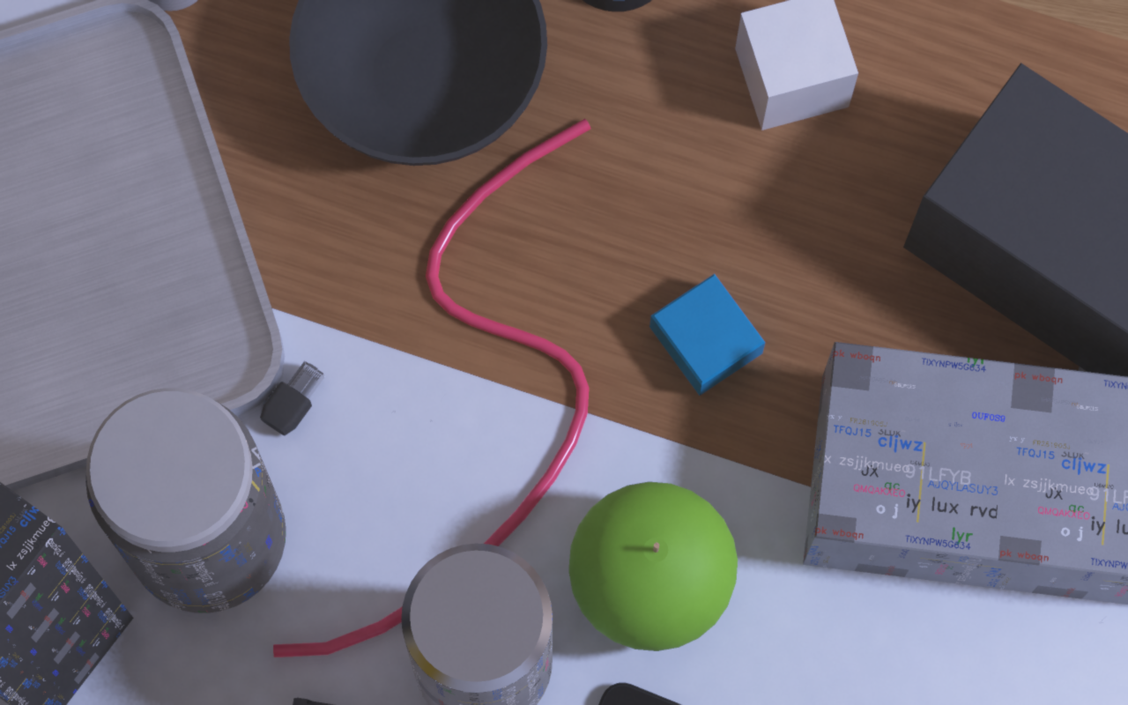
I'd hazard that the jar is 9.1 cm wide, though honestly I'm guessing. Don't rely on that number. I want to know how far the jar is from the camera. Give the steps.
Physical size ≈ 7.5 cm
Edges: (109, 539), (263, 462)
Size in the image = √((263 − 109)² + (539 − 462)²) = 172 px
Focal length ≈ 2770 px
Distance from the camera = focal length × physical size / size in the image = 2770 × 7.5 / 172 = 120.8 cm
